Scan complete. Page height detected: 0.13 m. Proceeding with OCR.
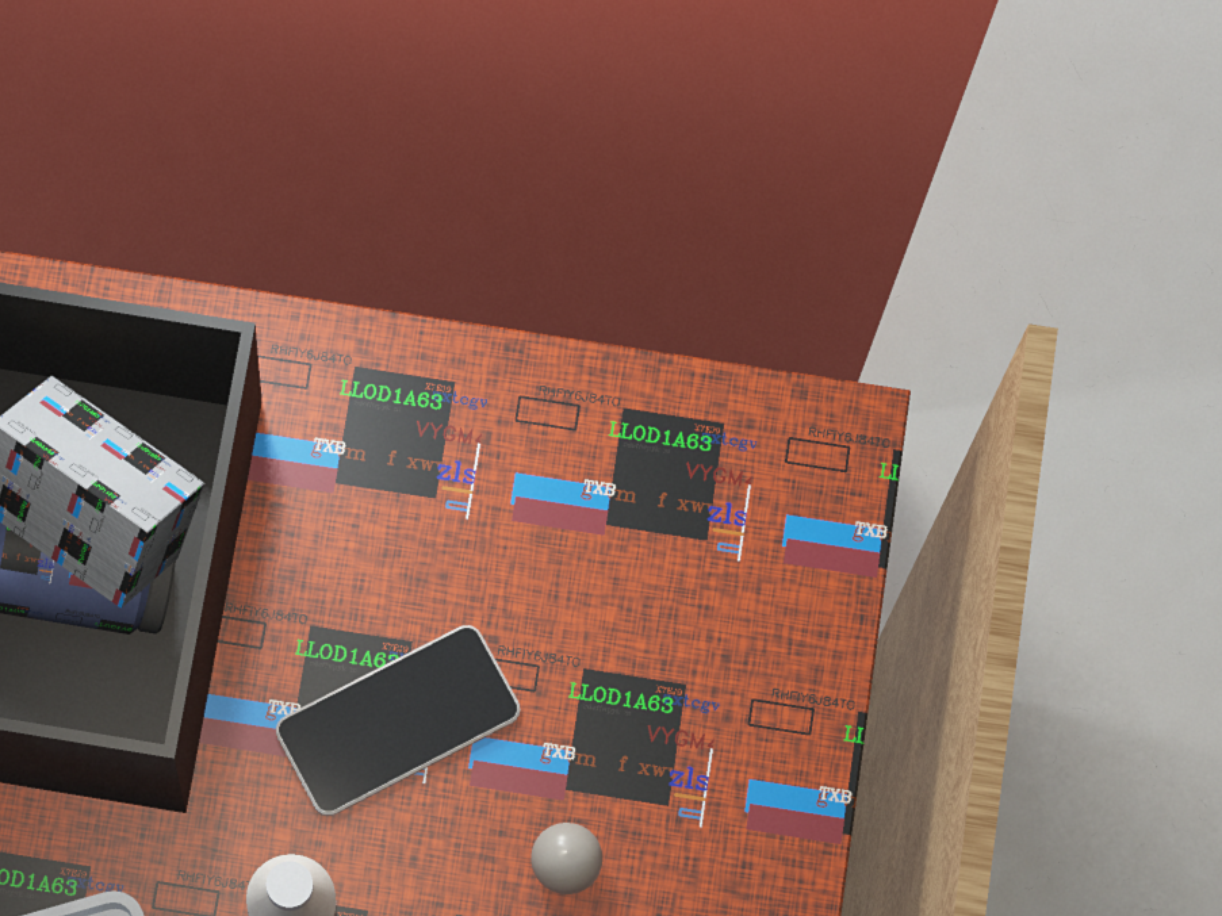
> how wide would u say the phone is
0.08 m
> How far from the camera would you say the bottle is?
2.62 m
